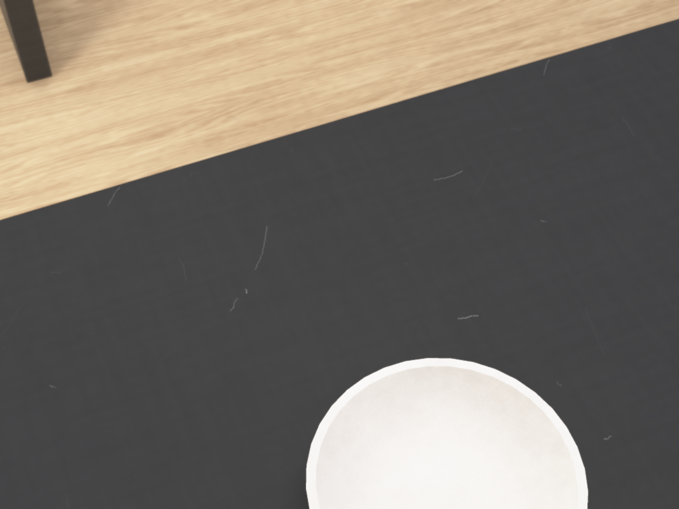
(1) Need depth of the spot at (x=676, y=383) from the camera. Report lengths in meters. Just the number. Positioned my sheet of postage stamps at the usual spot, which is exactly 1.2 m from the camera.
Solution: 0.387
